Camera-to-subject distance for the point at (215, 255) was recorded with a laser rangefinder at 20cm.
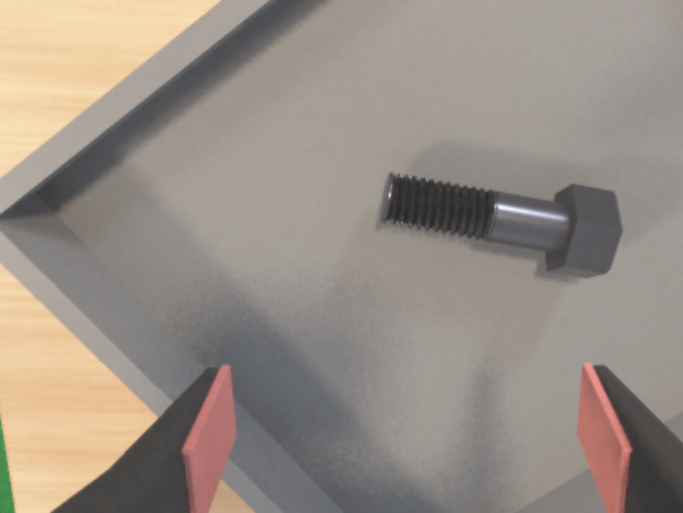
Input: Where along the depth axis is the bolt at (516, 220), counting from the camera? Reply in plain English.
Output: The distance from the camera to the bolt at (516, 220) is 17.4cm.
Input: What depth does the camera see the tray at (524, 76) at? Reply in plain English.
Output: The tray at (524, 76) sits 17.8cm from the camera.
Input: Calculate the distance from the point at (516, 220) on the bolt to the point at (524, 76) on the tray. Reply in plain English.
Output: A straight line from the point at (516, 220) on the bolt to the point at (524, 76) on the tray would be 3.8cm long.
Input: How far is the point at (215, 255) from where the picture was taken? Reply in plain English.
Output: The depth of the point at (215, 255) is 20cm.
